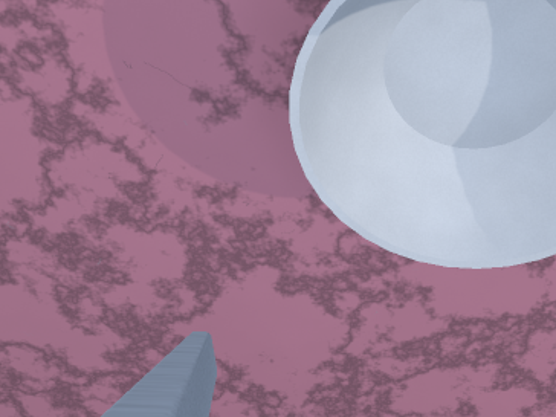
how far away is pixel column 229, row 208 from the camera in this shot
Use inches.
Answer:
12.7
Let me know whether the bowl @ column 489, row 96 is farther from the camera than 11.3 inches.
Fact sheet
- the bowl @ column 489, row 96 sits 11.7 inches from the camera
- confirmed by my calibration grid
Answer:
Yep
